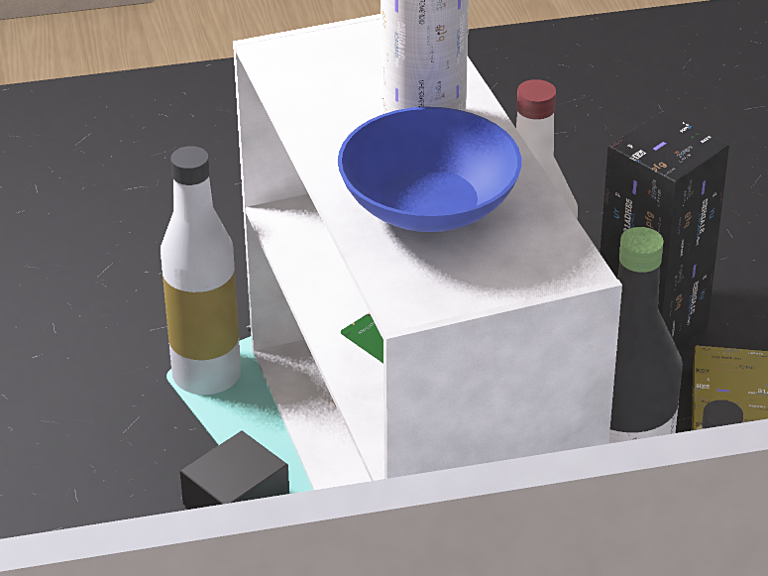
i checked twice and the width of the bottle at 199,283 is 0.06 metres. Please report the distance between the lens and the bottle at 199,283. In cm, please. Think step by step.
True span ≈ 6.0 cm (from the question)
Edge pixels: (163, 272), (234, 267)
Span in pixels = √((234 − 163)² + (272 − 267)²) = 71 px
Focal length ≈ 2060 px
Depth = focal length × true span / span in pixels = 2060 × 6.0 / 71 = 174.1 cm
